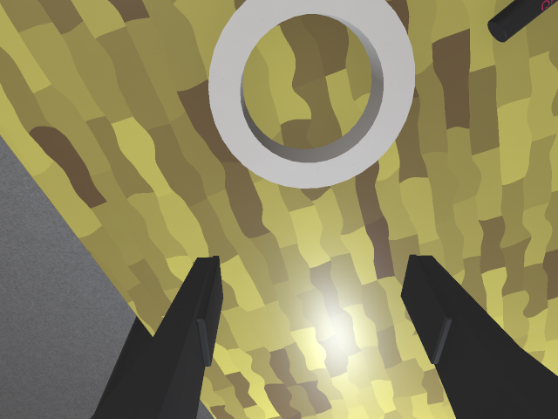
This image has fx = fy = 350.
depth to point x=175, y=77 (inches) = 8
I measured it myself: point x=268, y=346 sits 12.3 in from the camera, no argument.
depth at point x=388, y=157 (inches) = 9.1
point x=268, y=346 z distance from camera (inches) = 12.3
